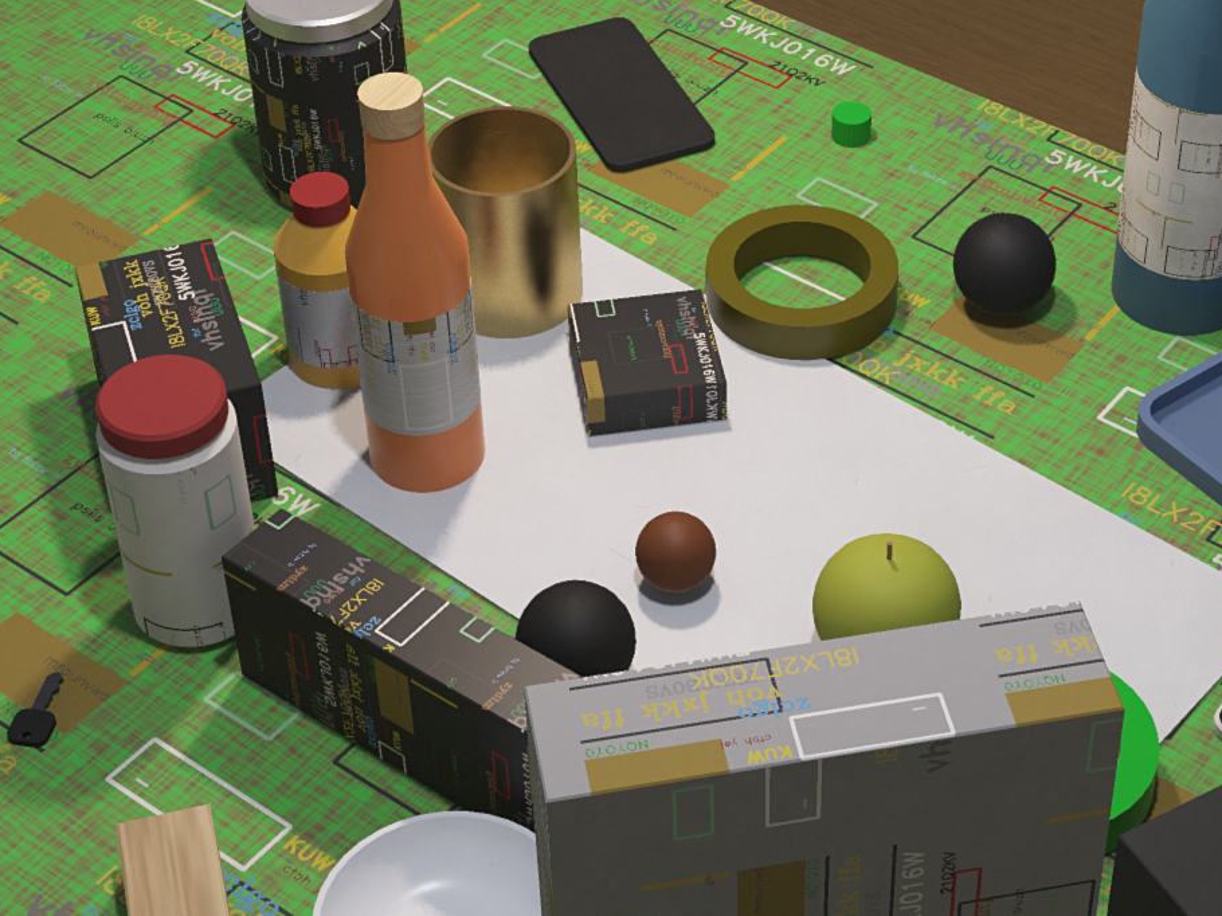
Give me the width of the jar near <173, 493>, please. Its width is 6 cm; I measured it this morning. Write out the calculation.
Physical span = 6.0 cm (as stated)
There's nothing to calculate: the width is 6.0 cm.
